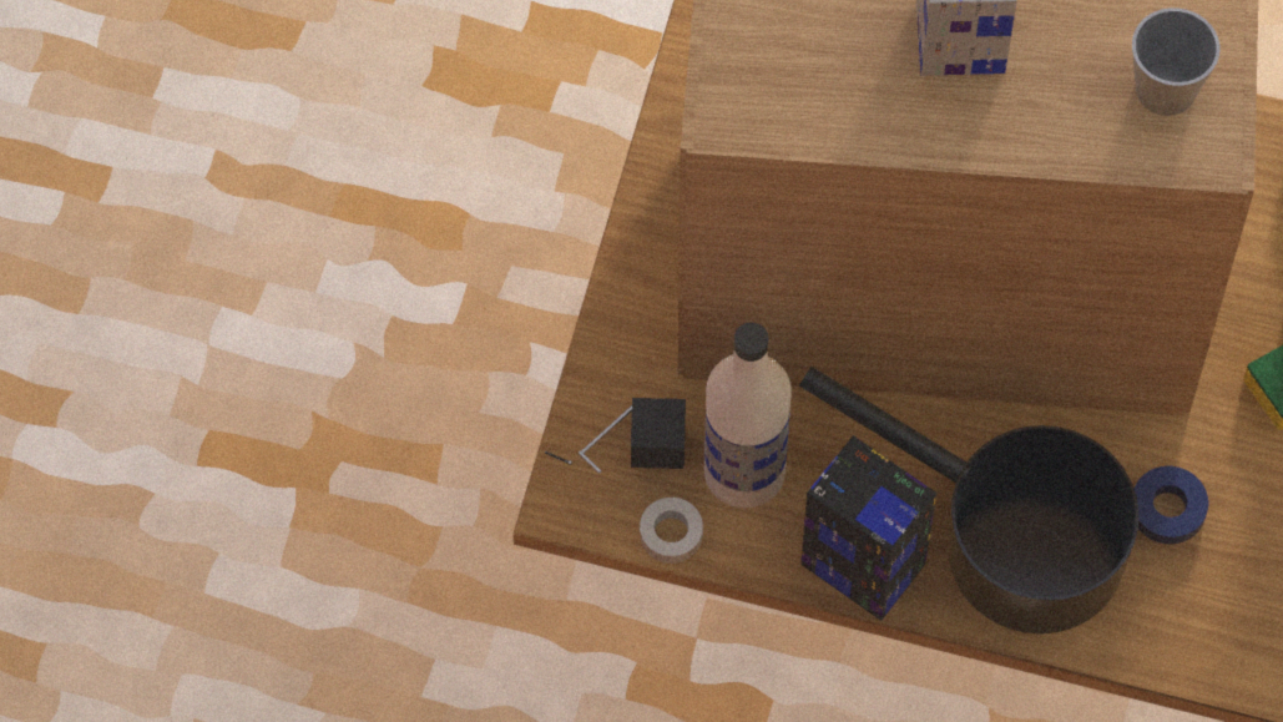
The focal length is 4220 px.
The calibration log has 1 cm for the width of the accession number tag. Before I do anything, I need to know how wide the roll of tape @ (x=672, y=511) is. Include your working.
Distance ≈ 389.2 cm
Opposite edges: (640, 530), (702, 530)
Size in pixels = 702 - 640 = 62 px
Physical size = distance * size in pixels / focal length = 389.2 * 62 / 4220 = 5.7 cm
